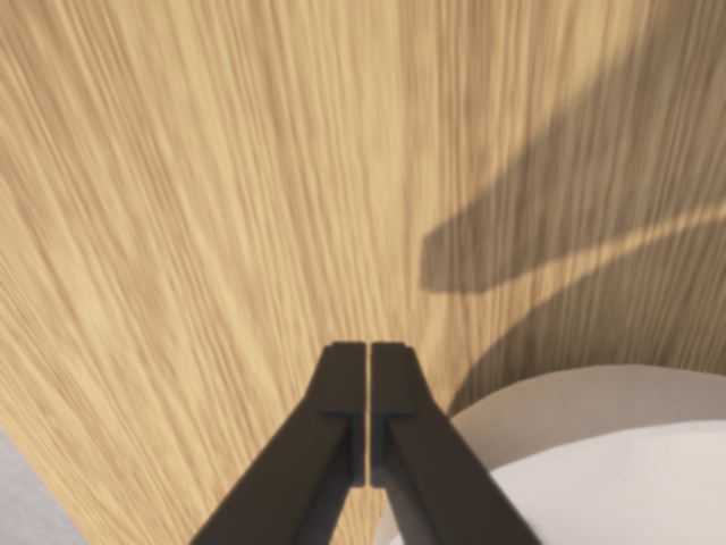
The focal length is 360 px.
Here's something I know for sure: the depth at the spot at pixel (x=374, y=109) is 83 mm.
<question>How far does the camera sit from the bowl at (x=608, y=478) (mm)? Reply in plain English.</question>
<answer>The depth is 129 mm.</answer>
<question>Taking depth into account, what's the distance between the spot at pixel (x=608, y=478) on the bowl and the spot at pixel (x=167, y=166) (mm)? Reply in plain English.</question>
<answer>It comes to 174 mm.</answer>
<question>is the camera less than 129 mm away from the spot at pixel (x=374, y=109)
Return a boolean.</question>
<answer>true</answer>
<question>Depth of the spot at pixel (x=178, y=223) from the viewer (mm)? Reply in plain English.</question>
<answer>The depth is 96 mm.</answer>
